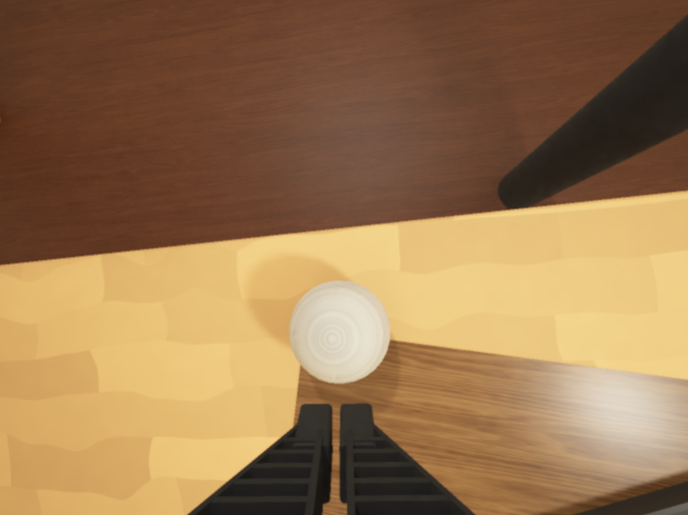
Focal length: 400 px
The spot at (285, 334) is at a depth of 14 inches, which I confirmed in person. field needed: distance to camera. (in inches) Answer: 14 inches.
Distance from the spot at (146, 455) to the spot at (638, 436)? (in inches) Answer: 16.3 inches.
